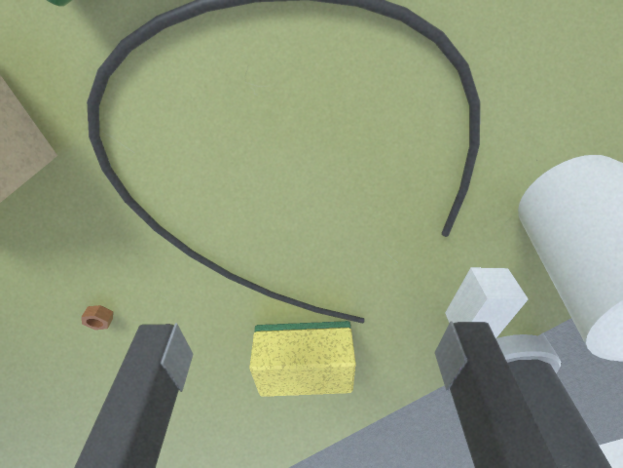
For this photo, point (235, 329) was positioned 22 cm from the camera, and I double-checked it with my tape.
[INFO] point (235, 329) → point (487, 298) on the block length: 15.9 cm.
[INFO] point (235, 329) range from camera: 22 cm.
